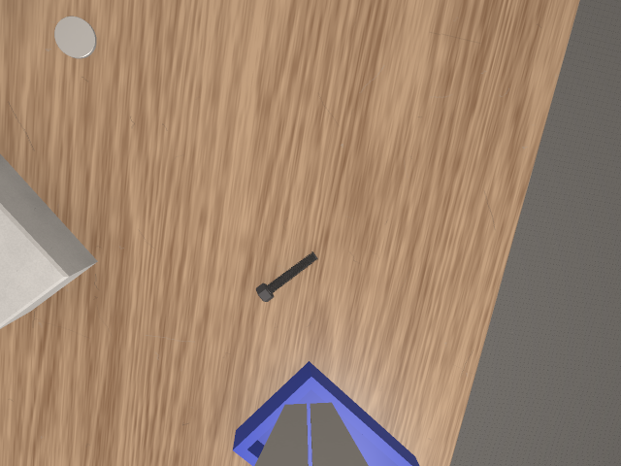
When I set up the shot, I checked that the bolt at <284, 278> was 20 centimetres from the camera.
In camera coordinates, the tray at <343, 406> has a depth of 21 centimetres.
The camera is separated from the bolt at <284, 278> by 20 centimetres.
